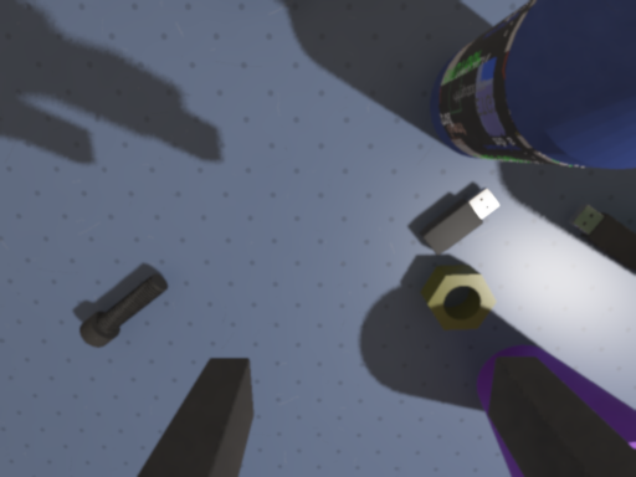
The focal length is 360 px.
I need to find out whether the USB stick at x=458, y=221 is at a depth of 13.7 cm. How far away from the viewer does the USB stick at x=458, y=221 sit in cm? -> I'd estimate 19.1 cm.
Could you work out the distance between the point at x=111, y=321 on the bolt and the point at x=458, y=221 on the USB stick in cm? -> Approximately 20 cm.
